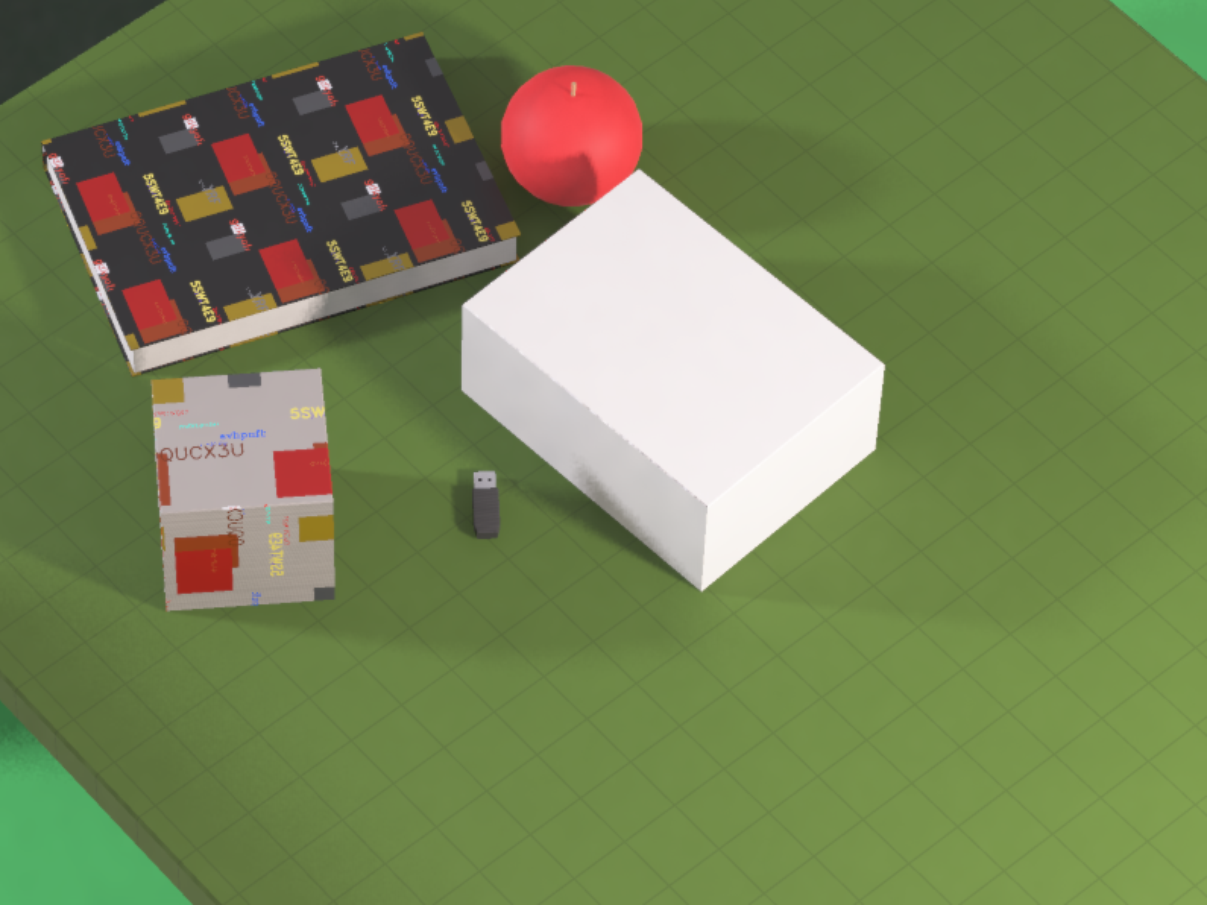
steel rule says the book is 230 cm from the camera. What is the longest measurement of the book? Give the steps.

Depth ≈ 230.0 cm (as stated)
Endpoints: (82, 260), (475, 143)
Size in pixels = √((475 − 82)² + (260 − 143)²) = 410 px
Focal length ≈ 5660 px
Physical size = depth × size in pixels ÷ focal length = 230.0 × 410 ÷ 5660 = 16.7 cm
